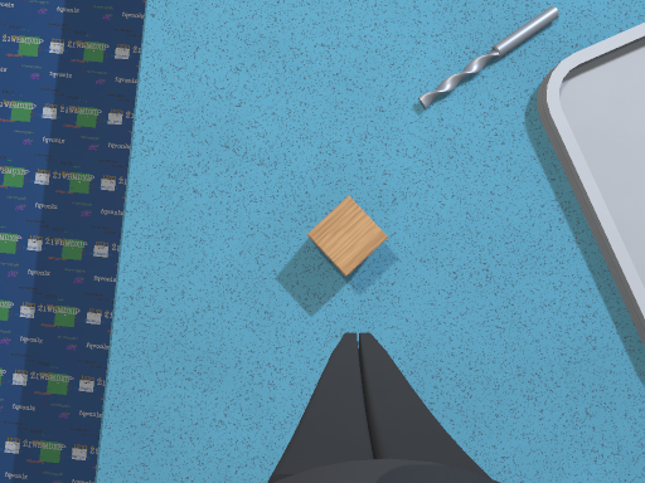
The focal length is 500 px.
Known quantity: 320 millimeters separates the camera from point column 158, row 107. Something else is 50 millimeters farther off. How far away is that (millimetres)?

Going by the figure you gave, it's 370 millimeters.

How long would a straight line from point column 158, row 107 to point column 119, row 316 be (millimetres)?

It comes to 137 millimeters.

